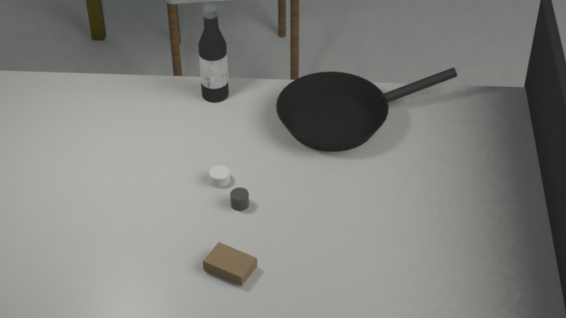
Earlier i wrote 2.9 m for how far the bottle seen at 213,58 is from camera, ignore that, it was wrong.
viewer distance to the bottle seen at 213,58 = 2.25 m
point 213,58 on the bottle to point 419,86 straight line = 0.45 m
